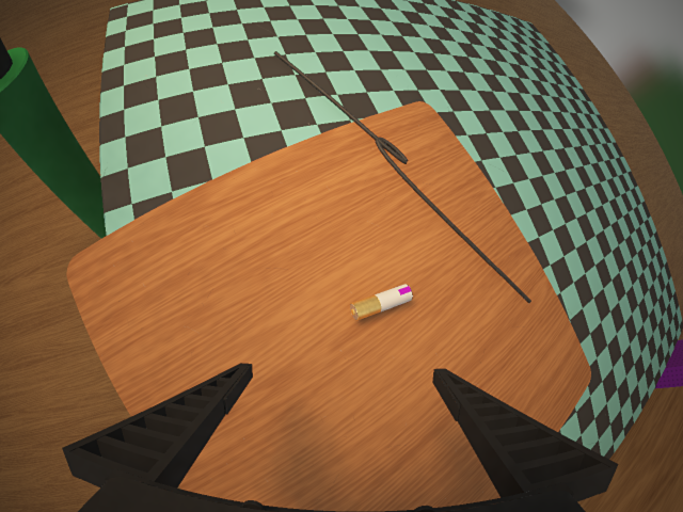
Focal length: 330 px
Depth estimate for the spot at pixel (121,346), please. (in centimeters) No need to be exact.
20
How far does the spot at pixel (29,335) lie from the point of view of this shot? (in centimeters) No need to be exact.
62
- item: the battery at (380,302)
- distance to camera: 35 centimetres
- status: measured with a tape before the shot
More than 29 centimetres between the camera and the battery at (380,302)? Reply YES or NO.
YES
